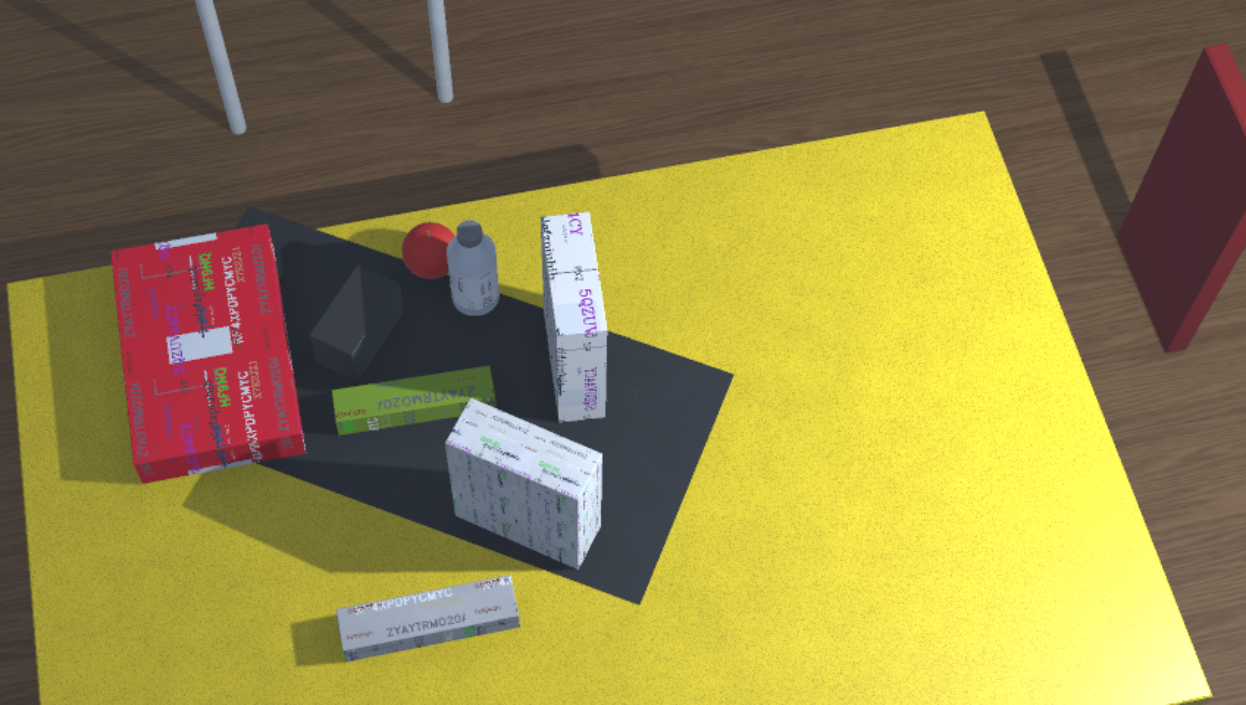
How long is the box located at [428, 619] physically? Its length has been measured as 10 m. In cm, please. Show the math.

10 m can't be right, so I'll go by the picture.
Depth ≈ 205.8 cm
Opposite edges: (341, 635), (515, 600)
Span in pixels = √((515 - 341)² + (635 - 600)²) = 177 px
Focal length ≈ 1880 px
Actual span = depth · span in pixels / focal length = 205.8 · 177 / 1880 = 19.4 cm
